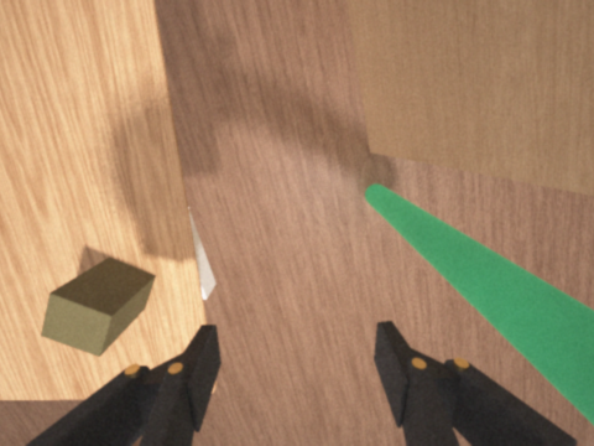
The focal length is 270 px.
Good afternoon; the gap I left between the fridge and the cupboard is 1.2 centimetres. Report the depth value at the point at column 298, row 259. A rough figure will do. 123 centimetres
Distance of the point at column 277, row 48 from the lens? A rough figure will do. 99 centimetres
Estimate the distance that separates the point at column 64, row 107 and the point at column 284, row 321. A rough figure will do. 129 centimetres
